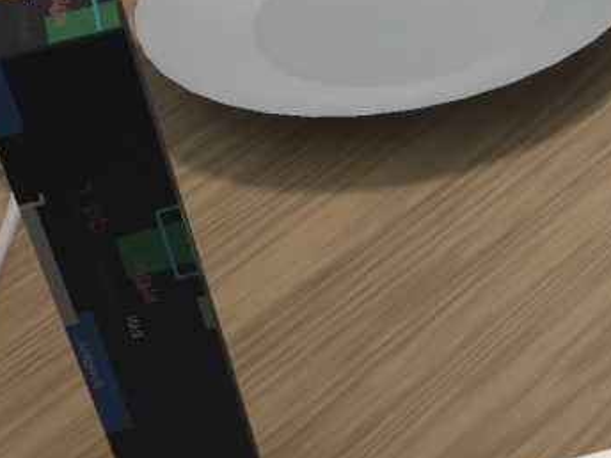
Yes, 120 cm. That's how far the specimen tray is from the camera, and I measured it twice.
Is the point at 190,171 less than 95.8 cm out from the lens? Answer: Yes.
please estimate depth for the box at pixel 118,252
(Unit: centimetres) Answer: 49
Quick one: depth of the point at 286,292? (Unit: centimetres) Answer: 66.3
